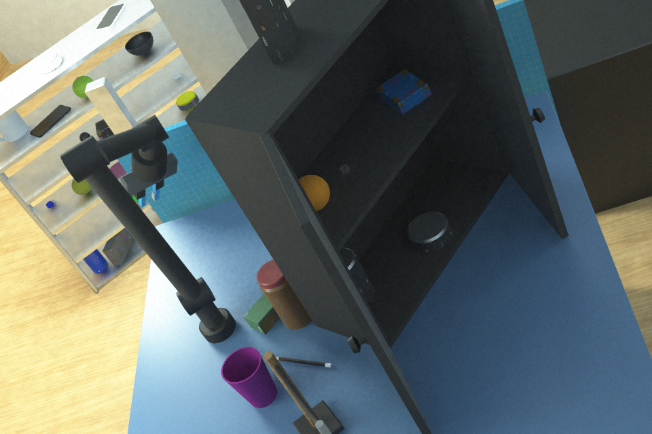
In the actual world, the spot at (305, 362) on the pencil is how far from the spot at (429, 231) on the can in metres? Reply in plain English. Measured point to point, the spot at (305, 362) on the pencil and the spot at (429, 231) on the can are 0.35 m apart.
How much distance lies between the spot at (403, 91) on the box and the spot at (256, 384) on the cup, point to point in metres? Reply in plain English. A straight line from the spot at (403, 91) on the box to the spot at (256, 384) on the cup would be 0.61 m long.
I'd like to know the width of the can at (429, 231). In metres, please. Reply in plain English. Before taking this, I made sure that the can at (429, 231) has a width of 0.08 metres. The width across the can at (429, 231) works out to 0.08 m.
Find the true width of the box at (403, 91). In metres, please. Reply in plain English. The box at (403, 91) measures 0.07 m across.
